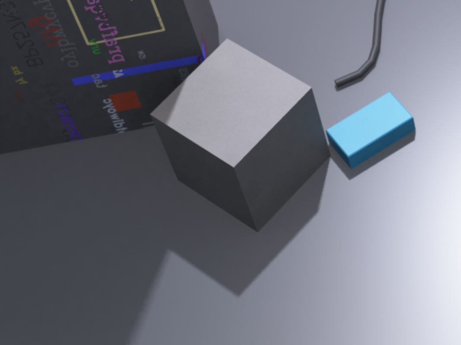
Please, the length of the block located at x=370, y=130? 3.6 centimetres
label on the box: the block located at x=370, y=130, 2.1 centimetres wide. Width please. 2.1 centimetres
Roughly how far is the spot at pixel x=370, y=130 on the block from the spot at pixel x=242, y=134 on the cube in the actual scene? 6.8 centimetres
